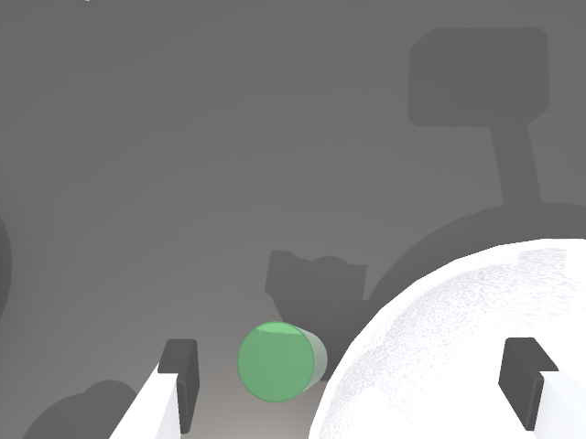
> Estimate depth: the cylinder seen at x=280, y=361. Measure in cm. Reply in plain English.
It's roughly 16.3 cm from the lens.
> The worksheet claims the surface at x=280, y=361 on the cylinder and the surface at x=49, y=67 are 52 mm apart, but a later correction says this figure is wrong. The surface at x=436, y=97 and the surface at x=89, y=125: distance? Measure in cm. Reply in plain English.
~17.4 cm
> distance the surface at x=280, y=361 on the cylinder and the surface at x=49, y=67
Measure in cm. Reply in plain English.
It's about 21.4 cm.
